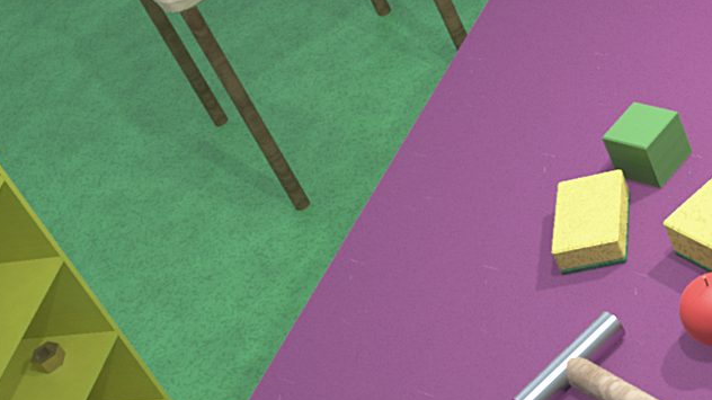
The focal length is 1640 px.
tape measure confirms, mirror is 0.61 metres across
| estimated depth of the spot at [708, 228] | 1.36 metres |
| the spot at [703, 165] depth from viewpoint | 1.49 metres |
